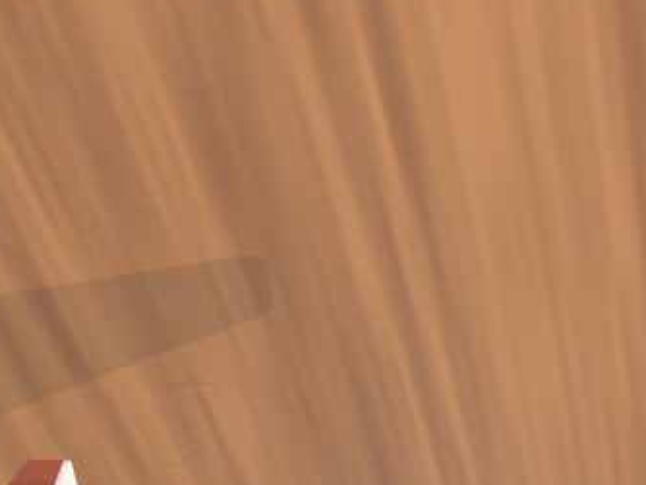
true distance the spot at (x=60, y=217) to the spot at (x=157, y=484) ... 6.6 centimetres.
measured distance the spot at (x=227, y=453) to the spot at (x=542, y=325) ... 7 centimetres.
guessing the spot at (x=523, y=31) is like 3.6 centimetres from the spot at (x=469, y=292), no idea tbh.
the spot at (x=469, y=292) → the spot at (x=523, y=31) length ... 5.1 centimetres.
